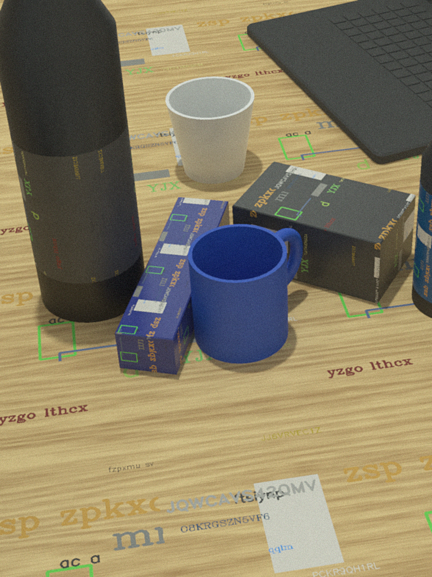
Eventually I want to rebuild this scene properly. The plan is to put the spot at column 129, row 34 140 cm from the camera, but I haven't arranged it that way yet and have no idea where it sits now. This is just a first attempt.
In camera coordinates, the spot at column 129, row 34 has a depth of 130 cm.
